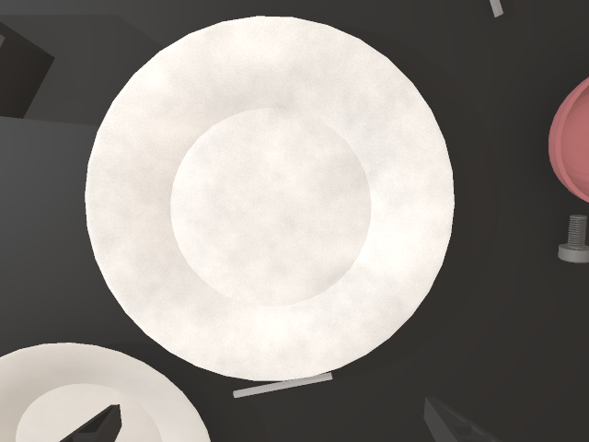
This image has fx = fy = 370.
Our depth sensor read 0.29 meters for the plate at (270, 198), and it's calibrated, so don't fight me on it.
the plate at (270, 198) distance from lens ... 0.29 meters
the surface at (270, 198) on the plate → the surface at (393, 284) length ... 0.119 meters
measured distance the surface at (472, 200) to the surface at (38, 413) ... 0.406 meters
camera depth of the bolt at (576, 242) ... 0.301 meters
